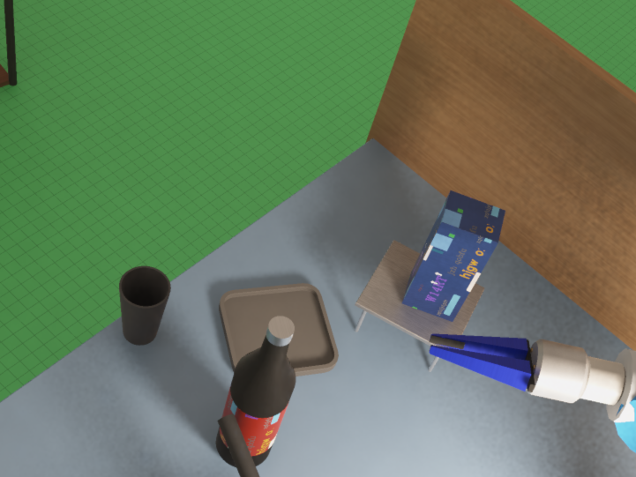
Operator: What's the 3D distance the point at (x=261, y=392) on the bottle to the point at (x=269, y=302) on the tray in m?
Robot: 0.331
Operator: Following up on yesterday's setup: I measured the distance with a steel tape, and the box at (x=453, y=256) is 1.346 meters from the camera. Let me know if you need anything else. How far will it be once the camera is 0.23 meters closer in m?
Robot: 1.116
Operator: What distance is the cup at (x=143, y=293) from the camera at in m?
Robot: 1.407
